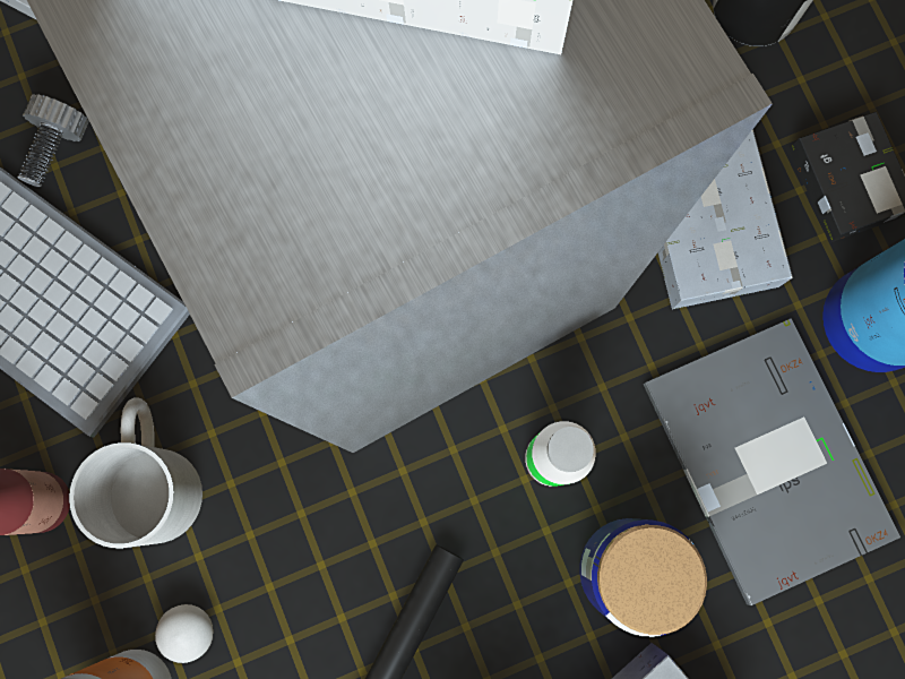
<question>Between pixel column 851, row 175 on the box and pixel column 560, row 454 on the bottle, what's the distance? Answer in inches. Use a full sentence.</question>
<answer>Taking depth into account, pixel column 851, row 175 on the box and pixel column 560, row 454 on the bottle are 14.1 inches apart.</answer>
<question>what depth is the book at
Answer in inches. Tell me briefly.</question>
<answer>Measured from the camera, the book is 31.6 inches away.</answer>
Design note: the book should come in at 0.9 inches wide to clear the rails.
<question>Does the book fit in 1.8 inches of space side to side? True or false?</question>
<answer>false</answer>
